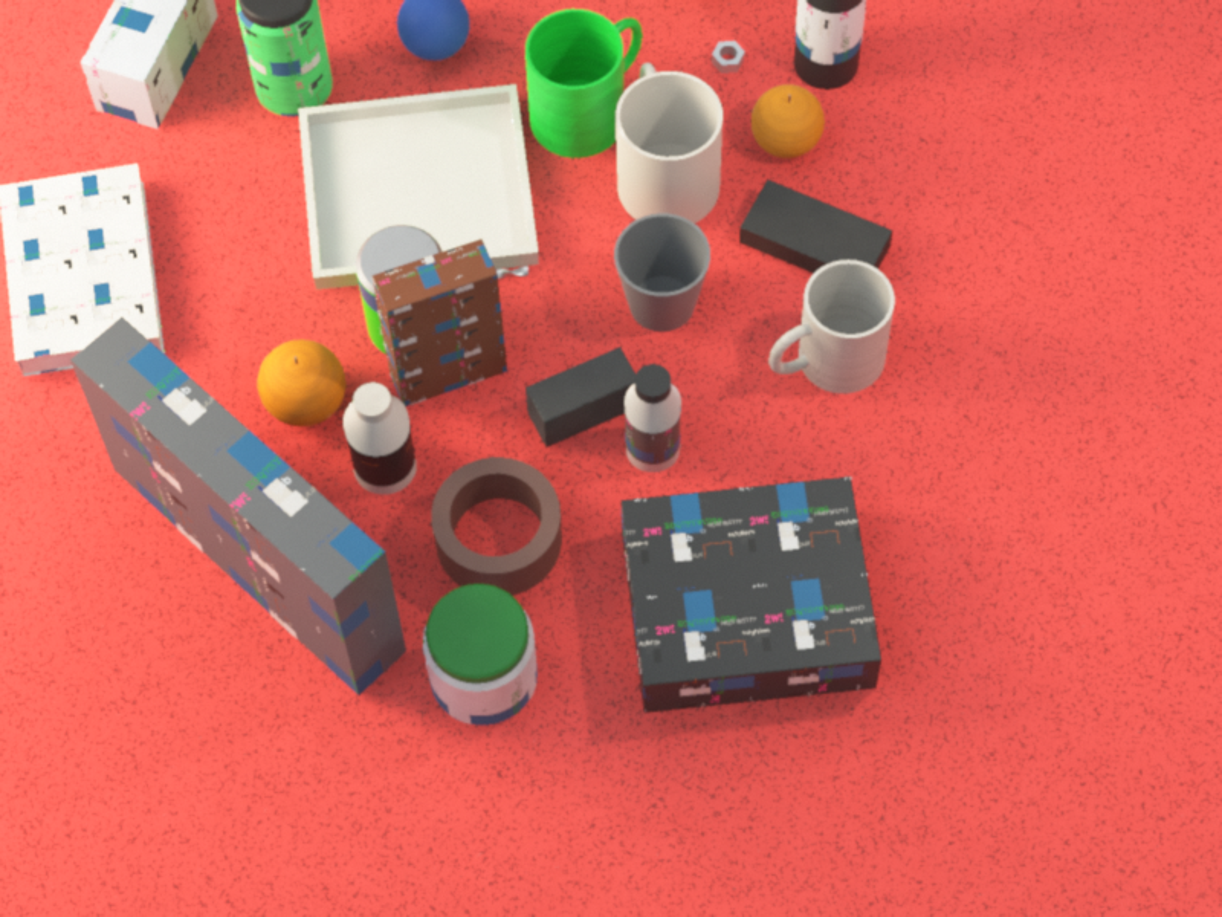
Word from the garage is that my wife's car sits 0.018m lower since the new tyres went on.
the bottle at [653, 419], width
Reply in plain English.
Width-wise, the bottle at [653, 419] comes in at 0.05m.
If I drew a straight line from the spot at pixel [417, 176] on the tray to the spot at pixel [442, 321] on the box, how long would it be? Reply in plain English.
Taking depth into account, the spot at pixel [417, 176] on the tray and the spot at pixel [442, 321] on the box are 0.25m apart.
